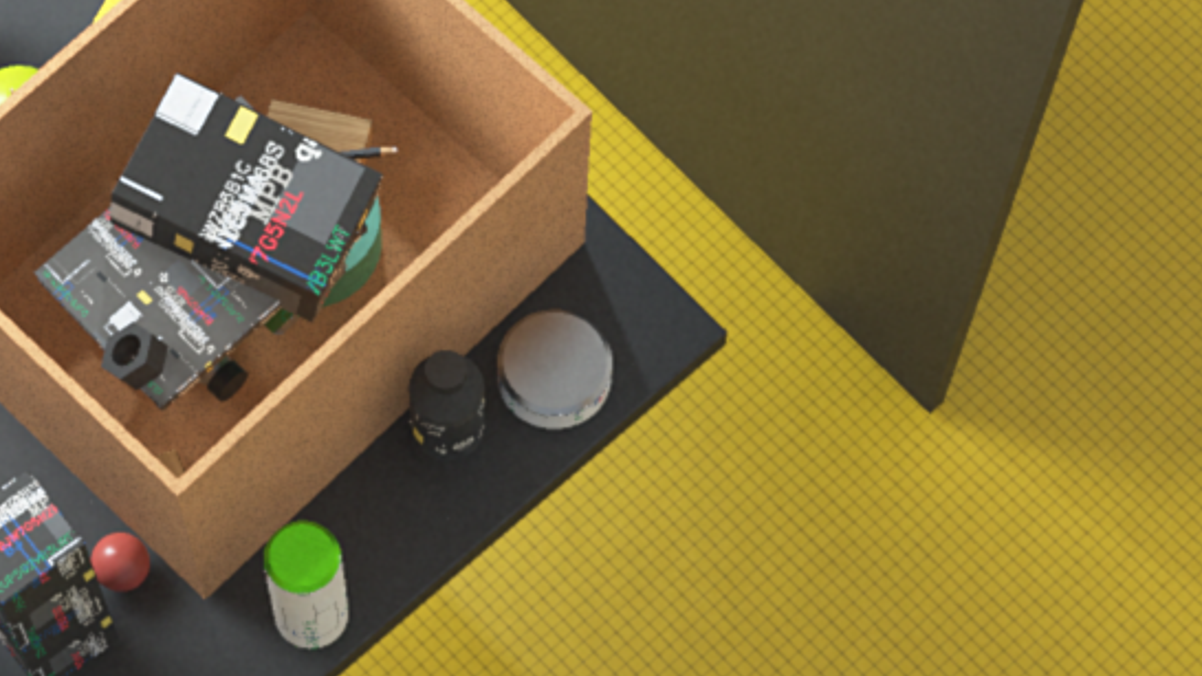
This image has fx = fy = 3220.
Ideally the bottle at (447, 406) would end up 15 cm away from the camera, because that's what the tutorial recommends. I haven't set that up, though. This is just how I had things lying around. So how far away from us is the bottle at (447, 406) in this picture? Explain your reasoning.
Physical span ≈ 5.2 cm
Edges: (410, 405), (483, 405)
Span in the image = 483 − 410 = 73 px
Distance = focal length × physical span ÷ span in the image = 3220 × 5.2 ÷ 73 = 229.4 cm
